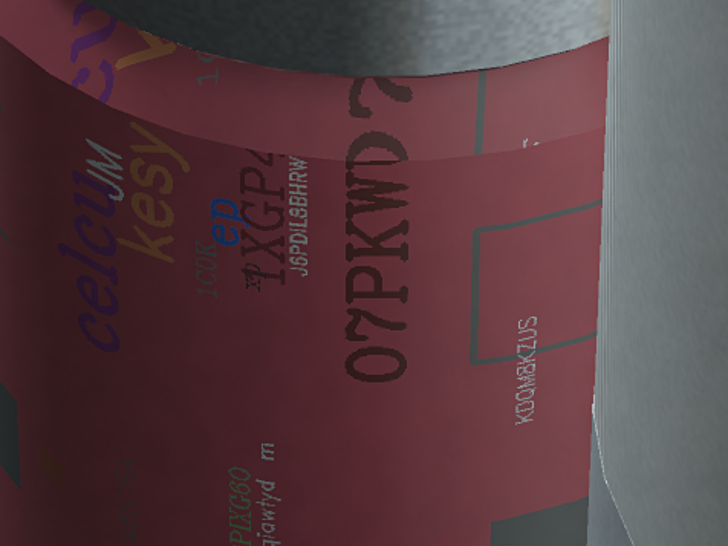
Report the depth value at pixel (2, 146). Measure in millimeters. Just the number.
540
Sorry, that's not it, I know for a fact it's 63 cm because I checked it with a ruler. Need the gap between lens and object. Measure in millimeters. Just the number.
630
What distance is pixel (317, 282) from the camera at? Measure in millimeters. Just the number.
616
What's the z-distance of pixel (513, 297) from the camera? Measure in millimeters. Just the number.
619
